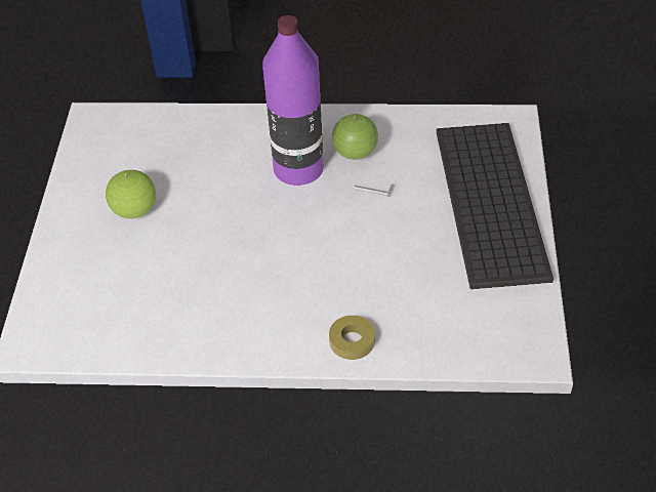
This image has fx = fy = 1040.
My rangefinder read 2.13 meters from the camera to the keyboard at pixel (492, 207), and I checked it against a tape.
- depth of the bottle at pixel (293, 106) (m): 2.05
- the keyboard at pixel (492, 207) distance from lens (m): 2.13
